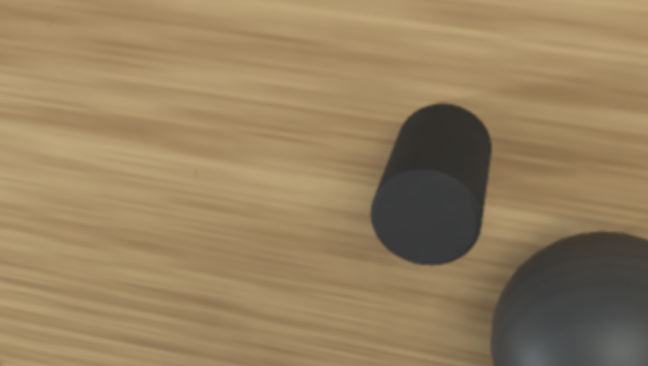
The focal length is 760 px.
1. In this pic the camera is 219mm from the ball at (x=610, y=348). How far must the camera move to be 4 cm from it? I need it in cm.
17.9 cm.
